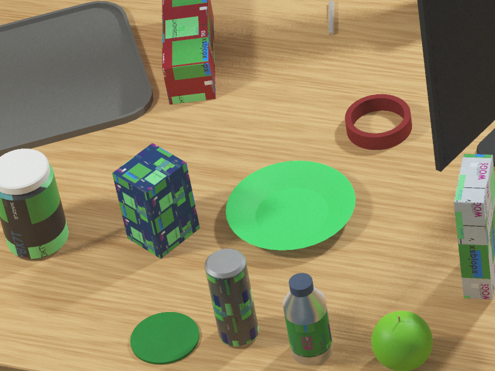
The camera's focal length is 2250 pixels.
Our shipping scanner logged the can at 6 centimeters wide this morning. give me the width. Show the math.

Real size = 6.0 cm (given)
Answer: 6.0 cm
